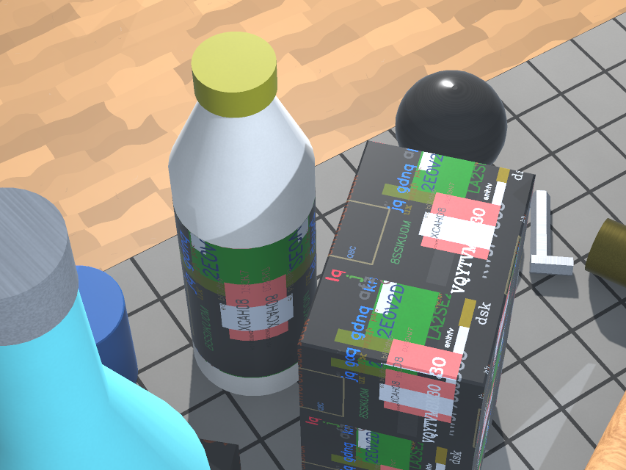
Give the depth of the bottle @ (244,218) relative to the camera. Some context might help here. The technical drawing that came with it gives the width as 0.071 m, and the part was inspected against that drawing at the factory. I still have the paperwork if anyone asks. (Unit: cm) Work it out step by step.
Real size = 7.1 cm (your figure)
Opposite edges: (174, 215), (314, 212)
Size in the image = √((314 - 174)² + (215 - 212)²) = 140 px
Focal length ≈ 1440 px
Distance from the camera = focal length · real size / size in the image = 1440 · 7.1 / 140 = 73.0 cm
